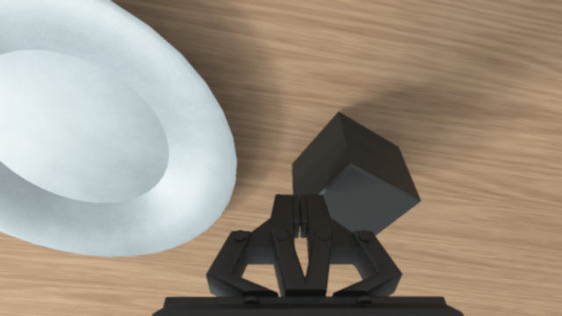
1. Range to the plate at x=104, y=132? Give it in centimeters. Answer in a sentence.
The plate at x=104, y=132 has a depth from the camera of 18 cm.
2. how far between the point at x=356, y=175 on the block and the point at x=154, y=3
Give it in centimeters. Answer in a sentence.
The point at x=356, y=175 on the block and the point at x=154, y=3 are 11 cm apart.
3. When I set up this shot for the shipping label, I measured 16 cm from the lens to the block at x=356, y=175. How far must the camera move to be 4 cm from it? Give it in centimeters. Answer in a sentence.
It works out to 12 cm.
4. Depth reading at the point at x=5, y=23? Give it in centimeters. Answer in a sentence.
The scene depth at the point at x=5, y=23 is 15 cm.
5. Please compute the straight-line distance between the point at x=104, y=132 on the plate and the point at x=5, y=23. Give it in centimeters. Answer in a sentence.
Between the point at x=104, y=132 on the plate and the point at x=5, y=23, the distance is 7 cm.
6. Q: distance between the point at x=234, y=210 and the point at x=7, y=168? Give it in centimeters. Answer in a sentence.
A string stretched from the point at x=234, y=210 to the point at x=7, y=168 would measure 14 cm.
